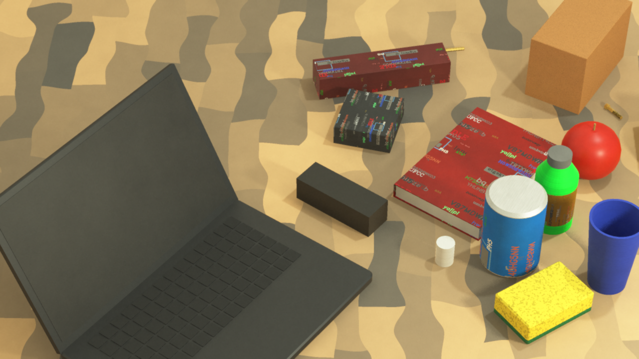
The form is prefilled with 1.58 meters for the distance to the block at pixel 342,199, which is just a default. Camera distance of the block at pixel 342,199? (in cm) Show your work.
Physical size ~ 5.2 cm
Edges: (332, 217), (351, 181)
Size in the image = sqrt((351 - 332)**2 + (217 - 181)**2) = 41 px
Focal length ~ 1610 px
Distance = focal length * physical size / size in the image = 1610 * 5.2 / 41 = 204.2 cm
